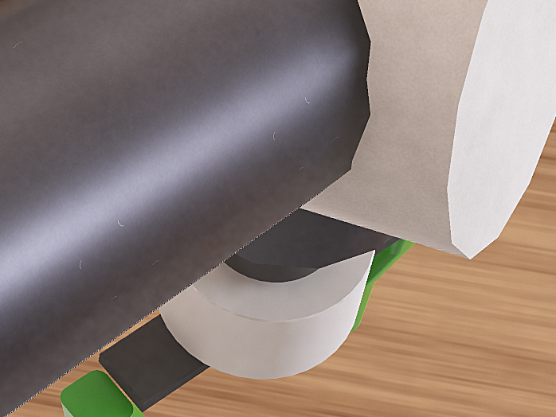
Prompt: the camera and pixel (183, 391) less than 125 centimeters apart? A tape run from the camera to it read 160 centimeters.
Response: nope

